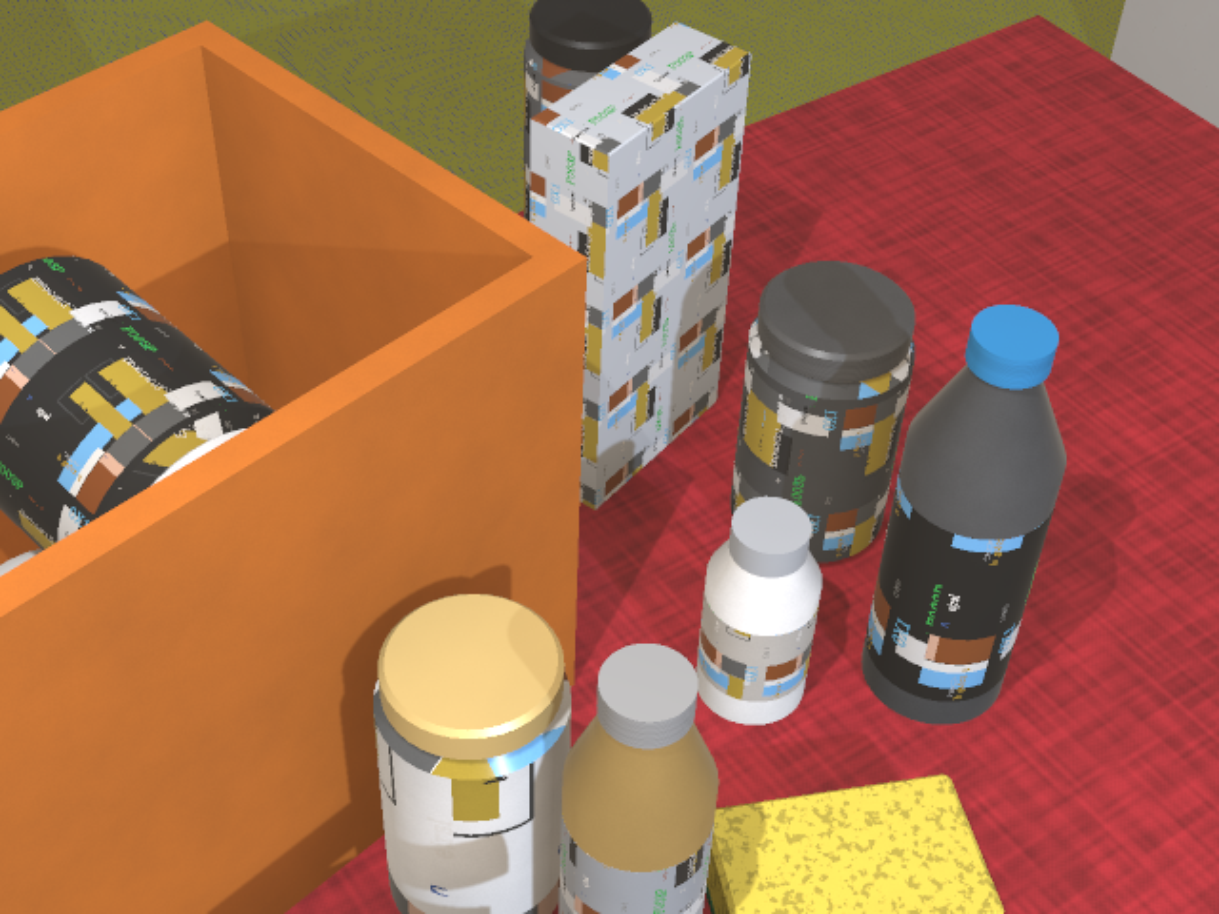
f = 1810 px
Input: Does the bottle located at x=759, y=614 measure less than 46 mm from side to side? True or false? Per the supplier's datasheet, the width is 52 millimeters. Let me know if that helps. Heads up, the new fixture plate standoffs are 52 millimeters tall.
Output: False
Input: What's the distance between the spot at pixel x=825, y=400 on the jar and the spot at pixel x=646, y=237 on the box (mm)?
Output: About 116 mm
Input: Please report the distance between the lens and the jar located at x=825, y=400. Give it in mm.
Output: About 851 mm
